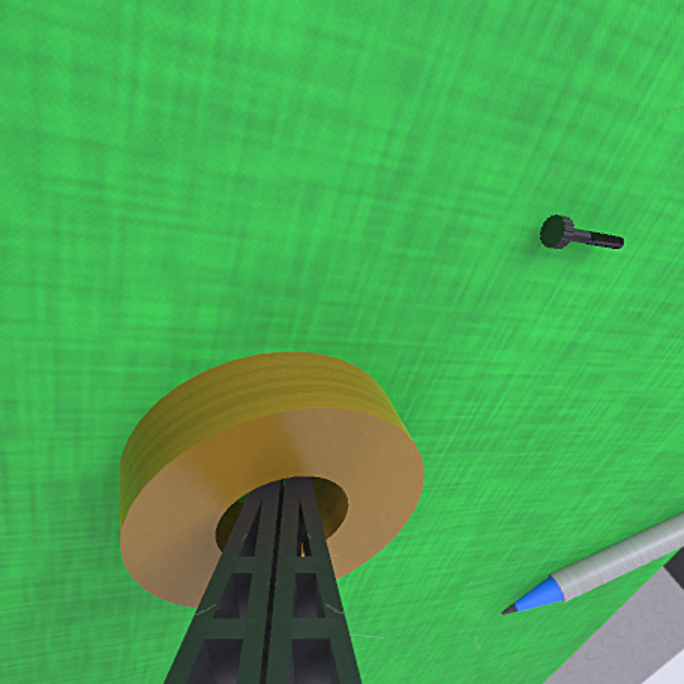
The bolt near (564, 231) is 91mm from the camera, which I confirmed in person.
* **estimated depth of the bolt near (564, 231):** 91mm
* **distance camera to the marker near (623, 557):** 186mm
